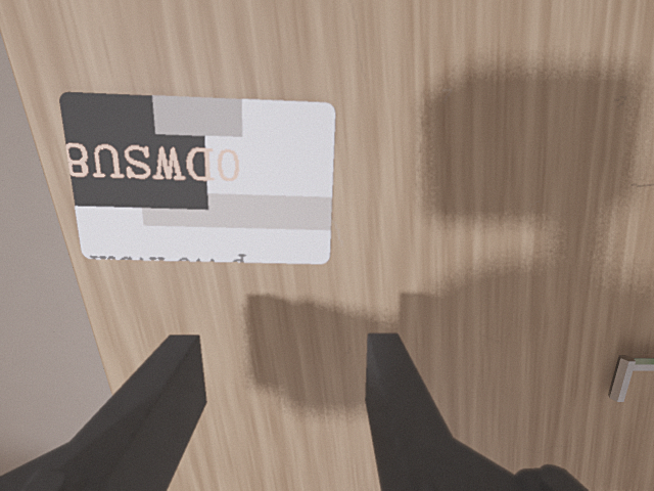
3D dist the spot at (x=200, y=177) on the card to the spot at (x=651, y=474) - 23.1 cm
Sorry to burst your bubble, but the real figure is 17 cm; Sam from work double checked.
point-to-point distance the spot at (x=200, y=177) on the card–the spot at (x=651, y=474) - 17 cm
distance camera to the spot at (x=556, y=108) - 8.5 cm
